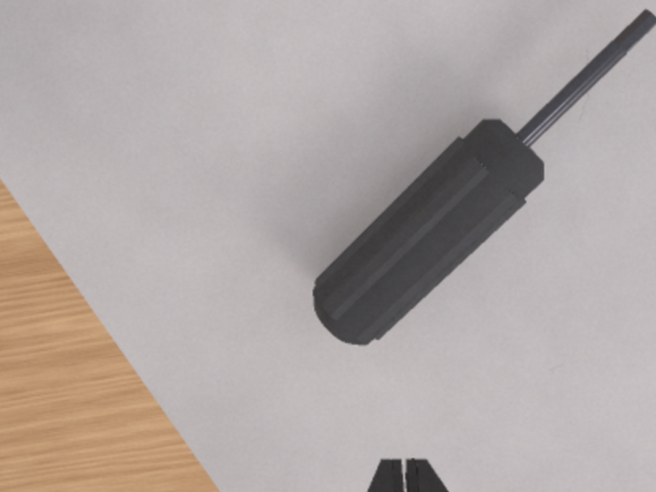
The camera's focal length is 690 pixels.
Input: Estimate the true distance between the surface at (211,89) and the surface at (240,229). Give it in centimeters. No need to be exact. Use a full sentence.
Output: Taking depth into account, the surface at (211,89) and the surface at (240,229) are 4 centimeters apart.
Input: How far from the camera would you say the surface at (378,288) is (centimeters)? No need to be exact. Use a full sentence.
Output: The z-distance from the camera to the surface at (378,288) is 18 centimeters.
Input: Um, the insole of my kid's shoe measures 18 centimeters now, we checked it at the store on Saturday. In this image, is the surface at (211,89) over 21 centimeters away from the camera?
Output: Nope
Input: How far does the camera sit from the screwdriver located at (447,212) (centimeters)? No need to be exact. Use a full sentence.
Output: The depth at the screwdriver located at (447,212) is 17 centimeters.
